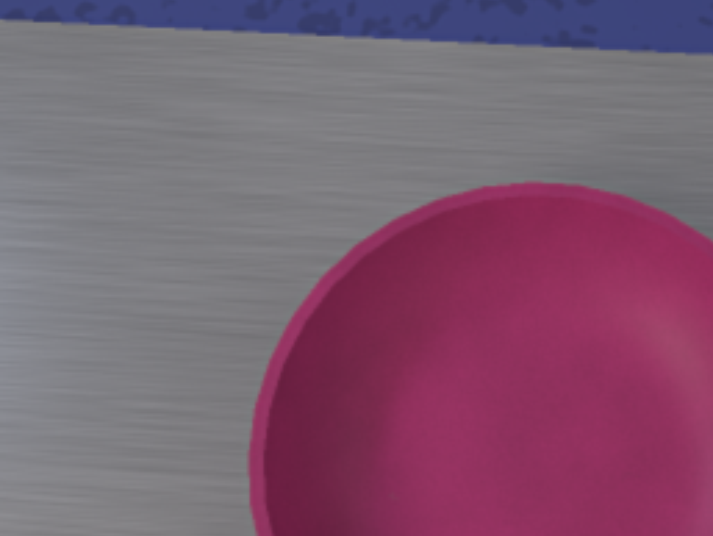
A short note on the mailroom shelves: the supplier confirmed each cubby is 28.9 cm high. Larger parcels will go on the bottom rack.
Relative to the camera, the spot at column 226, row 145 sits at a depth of 26.2 cm.
